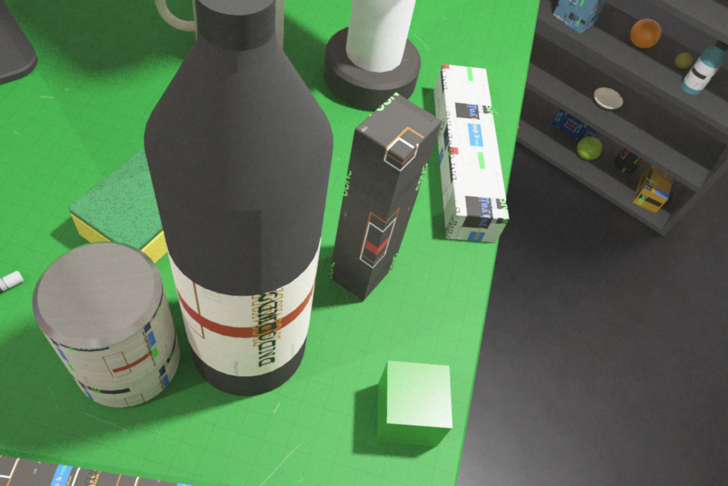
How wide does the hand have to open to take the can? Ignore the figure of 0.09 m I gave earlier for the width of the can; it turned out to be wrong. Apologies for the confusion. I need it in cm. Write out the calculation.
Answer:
Distance ≈ 37.9 cm
Endpoints: (60, 357), (163, 288)
Size in pixels = √((163 − 60)² + (357 − 288)²) = 124 px
Focal length ≈ 630 px
Actual size = distance × size in pixels / focal length = 37.9 × 124 / 630 = 7.5 cm
